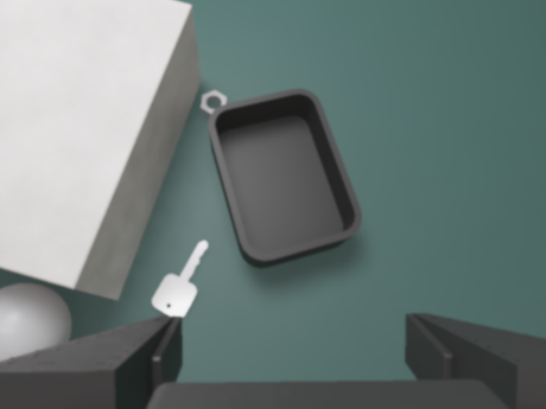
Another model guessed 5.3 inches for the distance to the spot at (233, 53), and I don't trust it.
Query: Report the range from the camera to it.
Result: The camera is separated from the spot at (233, 53) by 14.3 inches.
